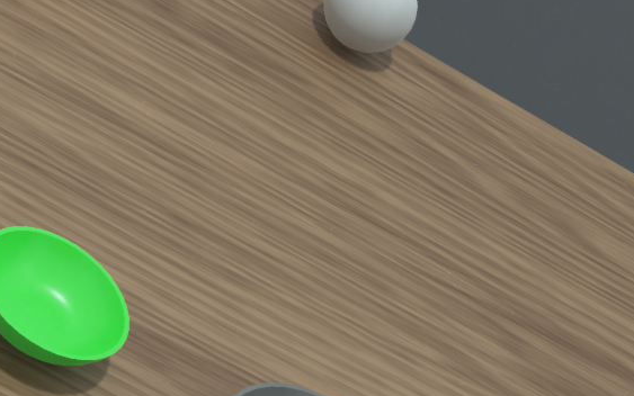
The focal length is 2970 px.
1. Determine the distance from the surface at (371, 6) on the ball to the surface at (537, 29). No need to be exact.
6 ft
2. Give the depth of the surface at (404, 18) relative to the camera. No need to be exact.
7 ft
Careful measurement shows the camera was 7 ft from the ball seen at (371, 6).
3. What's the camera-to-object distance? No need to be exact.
7 ft
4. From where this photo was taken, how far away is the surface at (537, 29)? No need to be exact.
14 ft
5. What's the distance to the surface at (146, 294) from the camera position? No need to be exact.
6 ft
